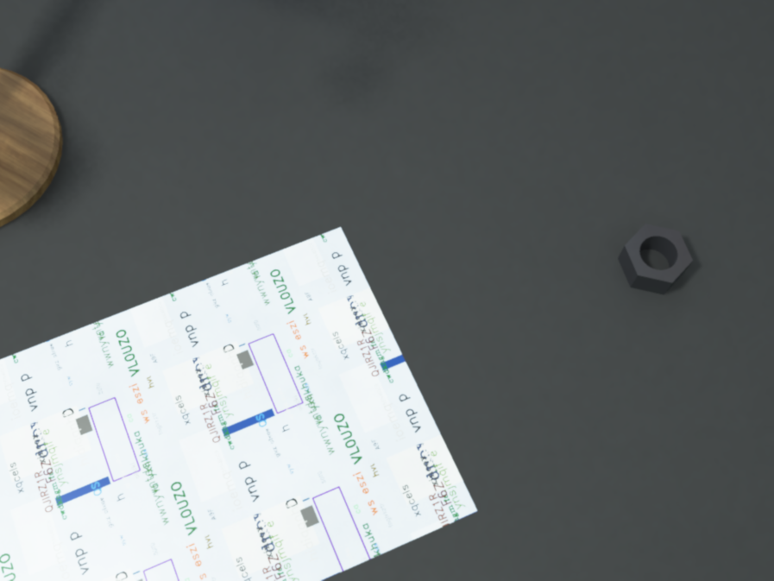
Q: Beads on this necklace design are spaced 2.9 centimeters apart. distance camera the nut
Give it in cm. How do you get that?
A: Actual size ~ 4.8 cm
Edge pixels: (630, 285), (679, 232)
Size in pixels = sqrt((679 - 630)**2 + (285 - 232)**2) = 72 px
Focal length ~ 1040 px
Depth = focal length * actual size / size in pixels = 1040 * 4.8 / 72 = 69.3 cm
